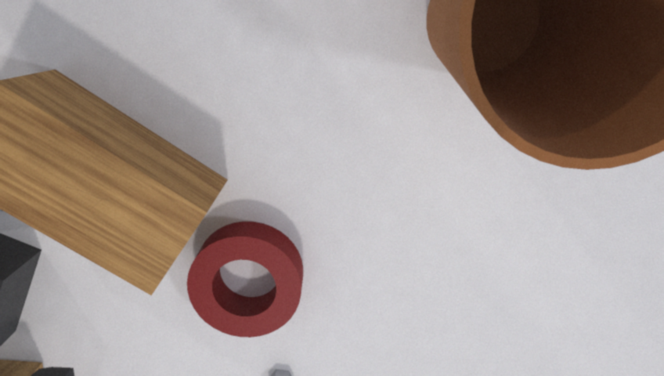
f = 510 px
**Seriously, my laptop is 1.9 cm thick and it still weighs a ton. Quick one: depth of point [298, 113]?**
About 24.3 cm.

